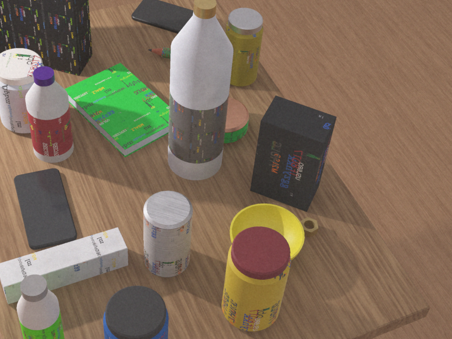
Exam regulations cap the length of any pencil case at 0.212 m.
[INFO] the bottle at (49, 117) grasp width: 0.061 m
